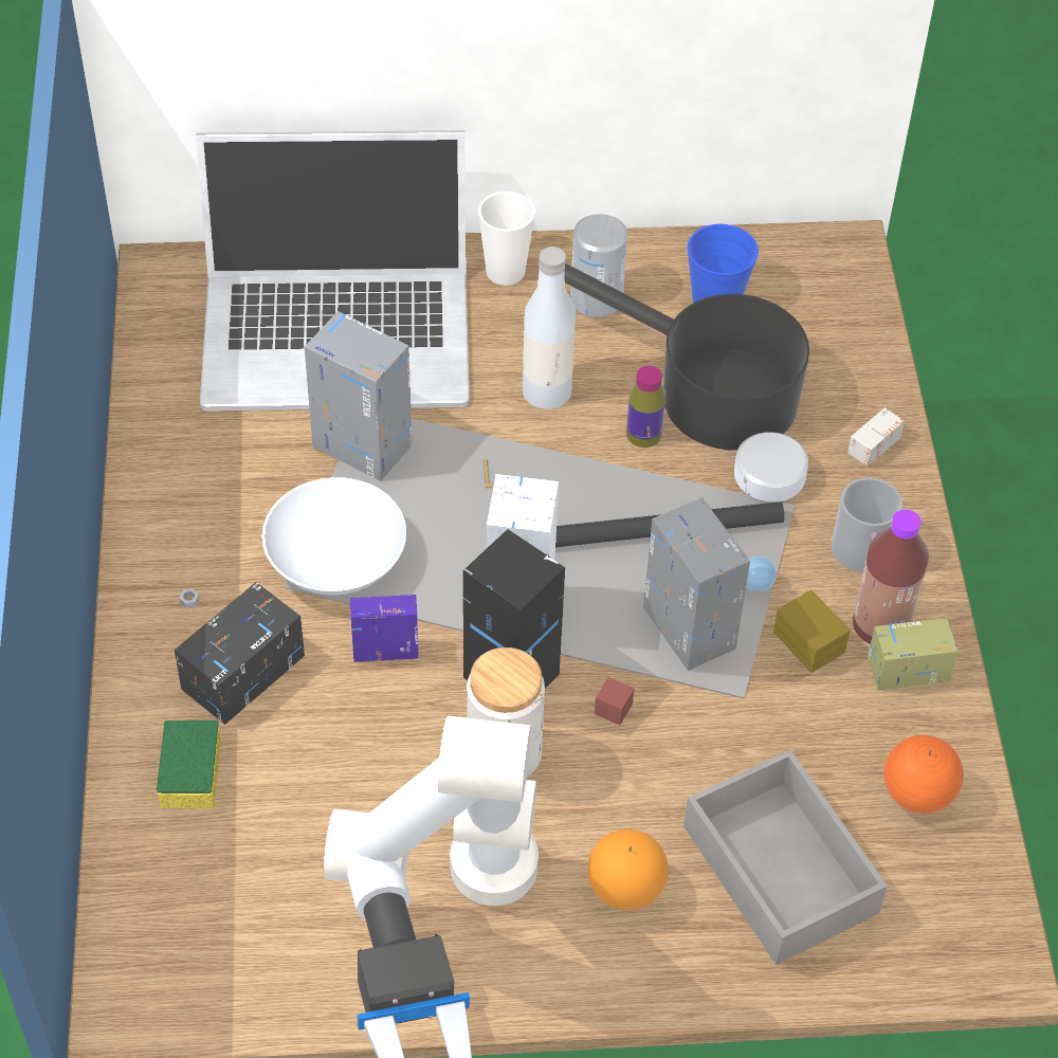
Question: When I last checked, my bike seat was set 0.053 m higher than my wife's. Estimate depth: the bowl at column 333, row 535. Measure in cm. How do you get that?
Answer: Actual size: about 16.2 cm
Edges: (262, 535), (405, 535)
Apparent size = 405 - 262 = 143 px
Focal length: about 2250 px
Depth = focal length * actual size / apparent size = 2250 * 16.2 / 143 = 254.9 cm
